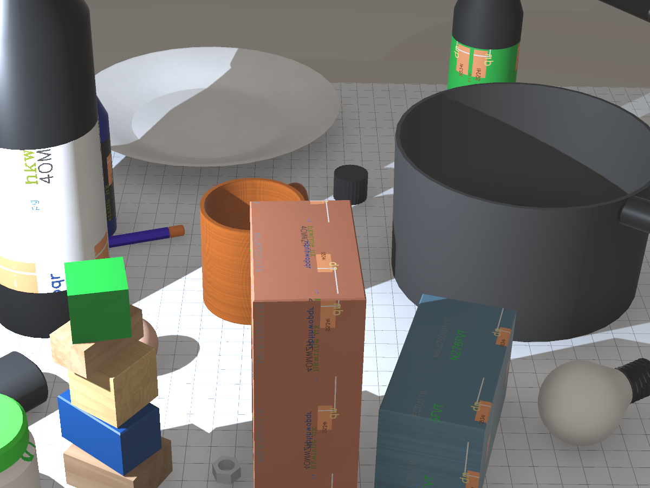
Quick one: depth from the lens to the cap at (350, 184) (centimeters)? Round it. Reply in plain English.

Roughly 108 cm from the viewpoint.

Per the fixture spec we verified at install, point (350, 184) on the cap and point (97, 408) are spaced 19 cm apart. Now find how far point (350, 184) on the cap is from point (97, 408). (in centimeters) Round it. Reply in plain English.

Straight line: 19 cm.

